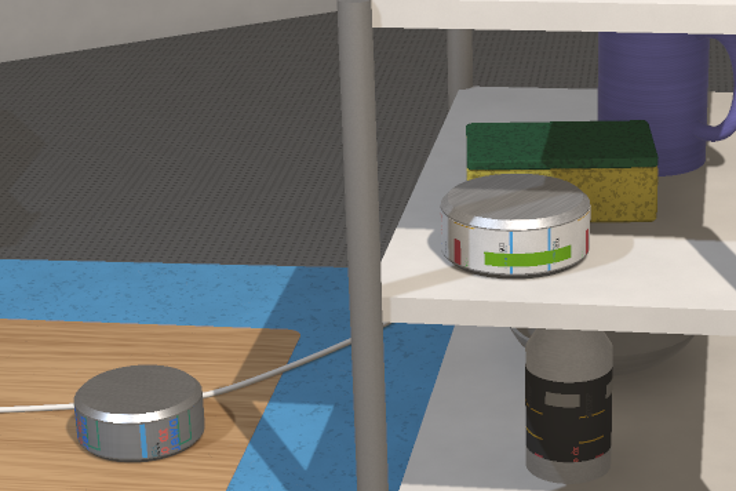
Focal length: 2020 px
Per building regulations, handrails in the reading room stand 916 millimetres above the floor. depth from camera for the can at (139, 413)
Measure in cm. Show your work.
Actual size ≈ 8.3 cm
Edges: (76, 418), (203, 408)
Apparent size = √((203 − 76)² + (418 − 408)²) = 127 px
Depth = focal length × actual size / apparent size = 2020 × 8.3 / 127 = 132.0 cm
